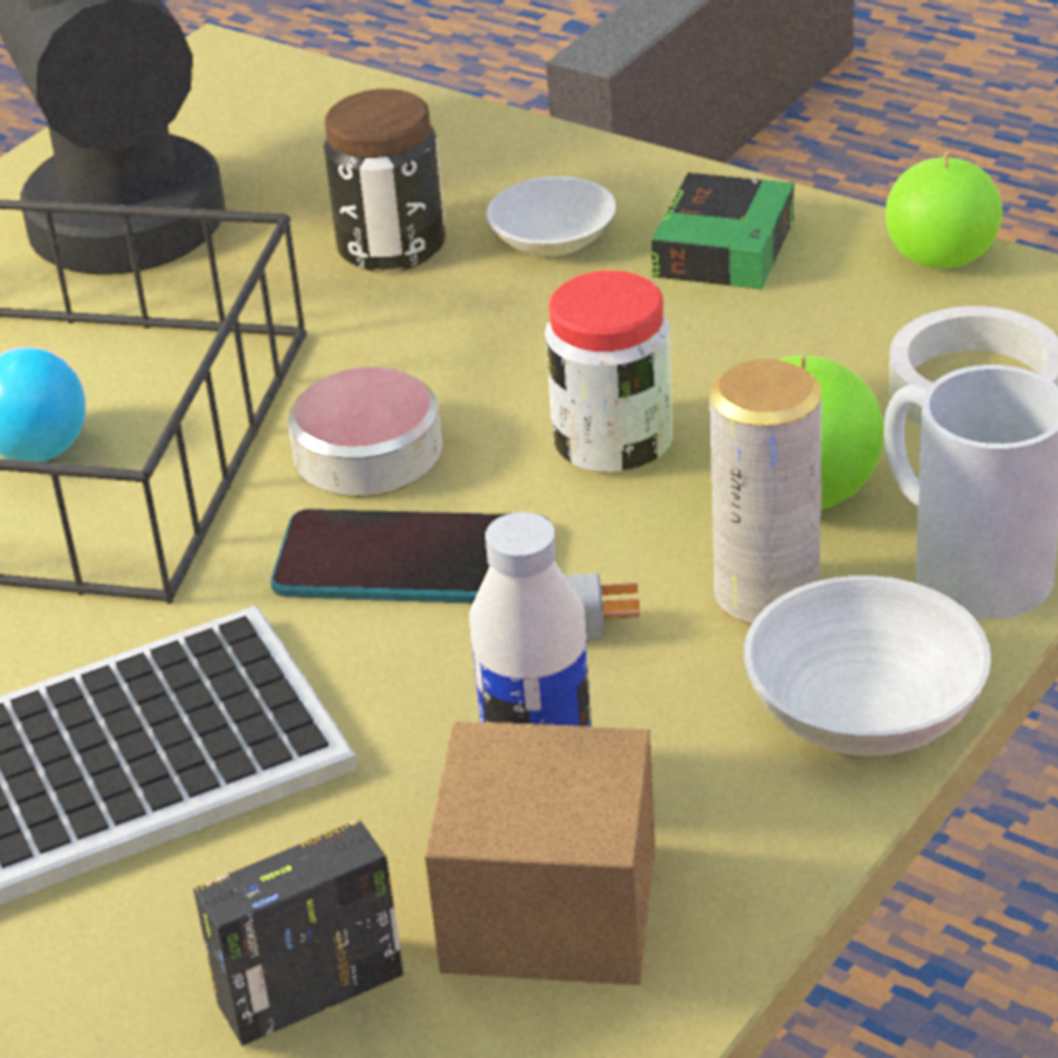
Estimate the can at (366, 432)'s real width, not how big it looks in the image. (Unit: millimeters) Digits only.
83
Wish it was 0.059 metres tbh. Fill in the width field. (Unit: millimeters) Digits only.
83
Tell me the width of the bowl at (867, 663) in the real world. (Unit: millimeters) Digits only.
114
